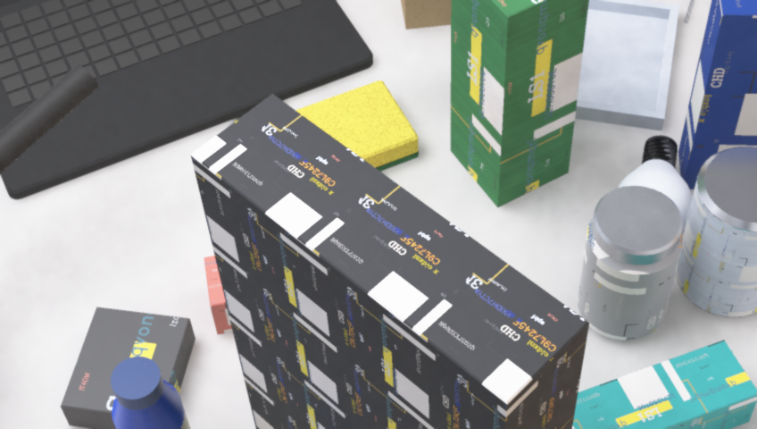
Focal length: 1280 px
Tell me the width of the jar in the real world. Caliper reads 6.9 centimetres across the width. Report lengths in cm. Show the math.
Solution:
Actual size: about 6.9 cm, as given
So the width is 6.9 cm.
